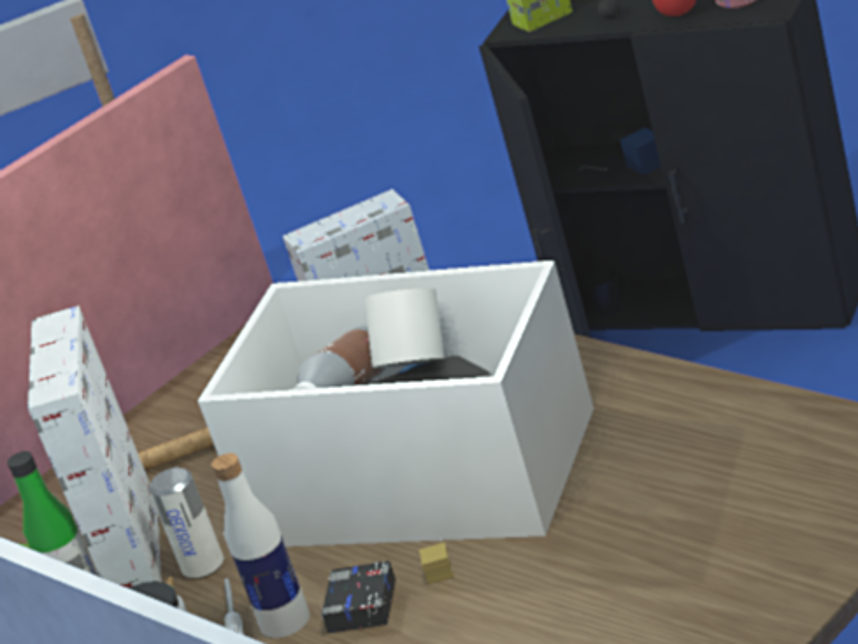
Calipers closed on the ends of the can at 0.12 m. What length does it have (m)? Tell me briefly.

0.12 m end to end.

